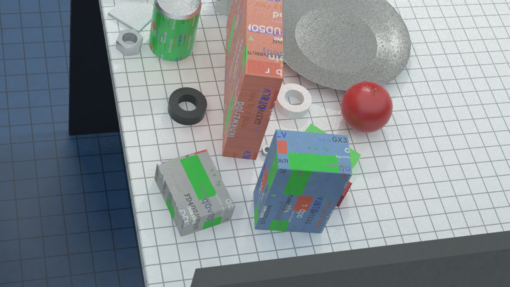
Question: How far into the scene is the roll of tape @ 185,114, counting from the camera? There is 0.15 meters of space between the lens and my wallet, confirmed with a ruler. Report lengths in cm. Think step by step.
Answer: Physical span ≈ 5.9 cm
Edges: (168, 102), (205, 110)
Span in the image = √((205 − 168)² + (110 − 102)²) = 38 px
Focal length ≈ 870 px
Distance from the camera = focal length × physical span ÷ span in the image = 870 × 5.9 ÷ 38 = 135.1 cm
